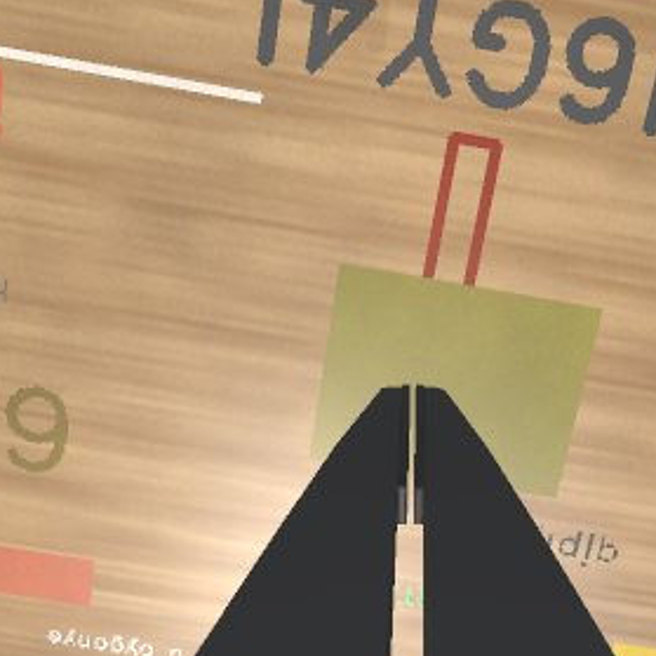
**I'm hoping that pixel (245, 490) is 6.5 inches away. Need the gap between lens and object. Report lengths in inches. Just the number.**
6.7

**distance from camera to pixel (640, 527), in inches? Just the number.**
6.2

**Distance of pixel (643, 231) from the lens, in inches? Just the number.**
5.2

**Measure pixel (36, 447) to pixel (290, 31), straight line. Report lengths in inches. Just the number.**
4.6

